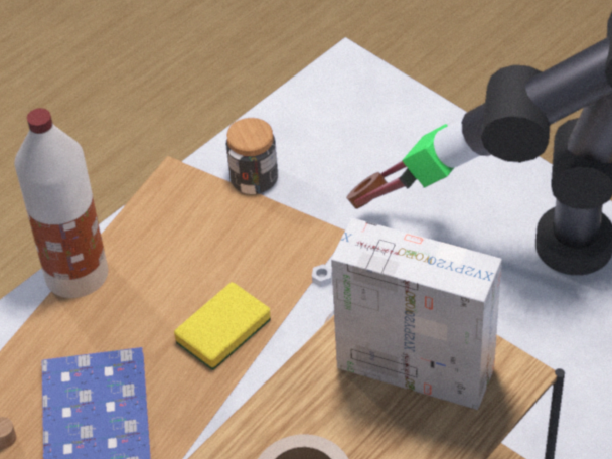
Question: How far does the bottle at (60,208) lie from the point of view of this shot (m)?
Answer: 2.12 m.

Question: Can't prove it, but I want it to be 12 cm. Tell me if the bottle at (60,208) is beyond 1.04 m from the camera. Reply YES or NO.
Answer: YES.

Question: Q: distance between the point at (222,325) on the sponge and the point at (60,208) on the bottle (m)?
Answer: 0.26 m.

